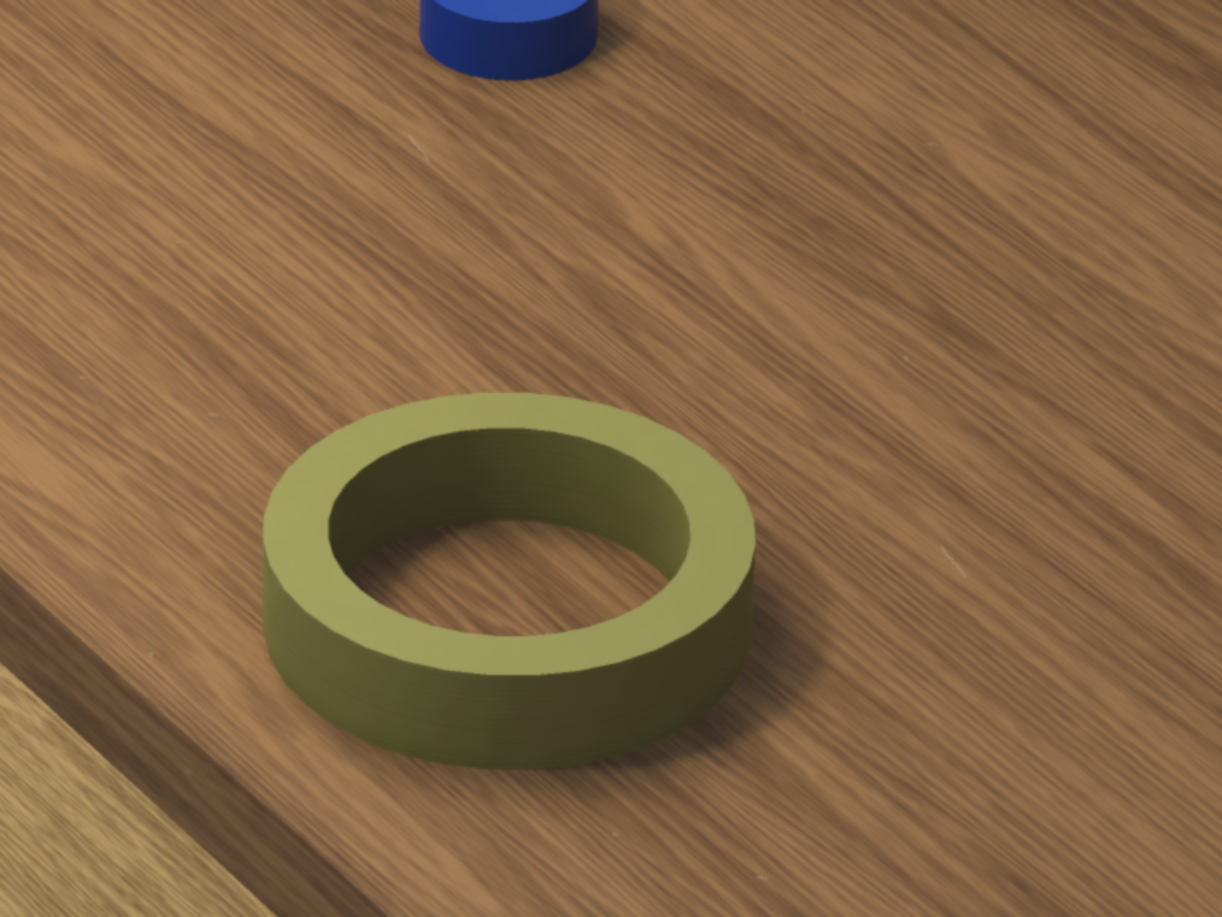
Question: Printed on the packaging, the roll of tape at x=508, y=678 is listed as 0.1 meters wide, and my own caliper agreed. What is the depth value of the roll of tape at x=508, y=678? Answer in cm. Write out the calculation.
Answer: Physical size = 10.0 cm (your figure)
Edges: (263, 580), (752, 580)
Size in the image = 752 - 263 = 489 px
Focal length: about 7300 px
Depth = focal length * physical size / size in the image = 7300 * 10.0 / 489 = 149.3 cm
